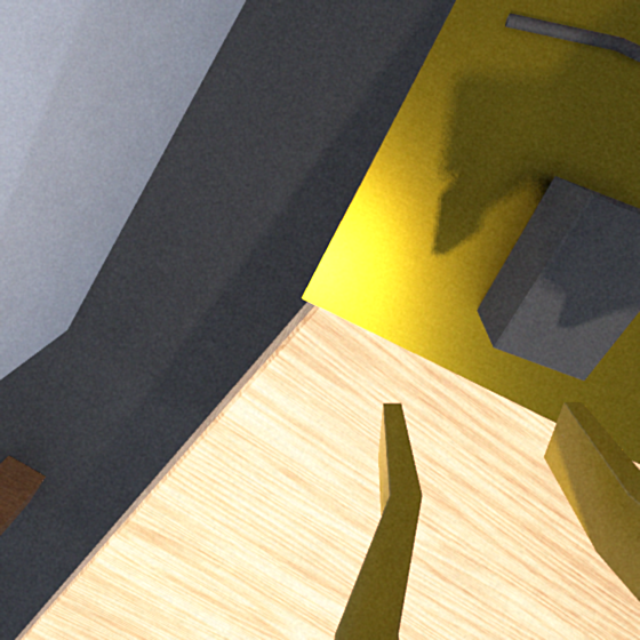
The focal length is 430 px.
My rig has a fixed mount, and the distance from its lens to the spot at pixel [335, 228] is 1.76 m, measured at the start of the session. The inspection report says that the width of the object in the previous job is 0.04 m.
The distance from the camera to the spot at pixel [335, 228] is 1.76 m.
